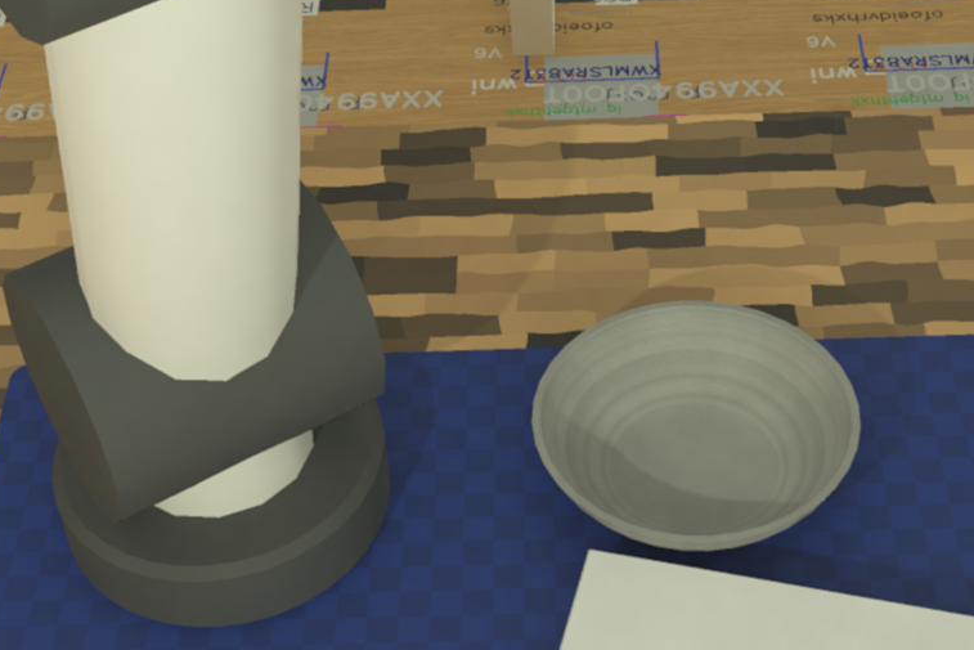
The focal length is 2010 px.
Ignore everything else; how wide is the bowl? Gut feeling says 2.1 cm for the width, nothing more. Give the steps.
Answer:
Distance ≈ 76.8 cm
Edges: (533, 426), (860, 426)
Apparent size = 860 − 533 = 327 px
True size = distance × apparent size ÷ focal length = 76.8 × 327 ÷ 2010 = 12.5 cm
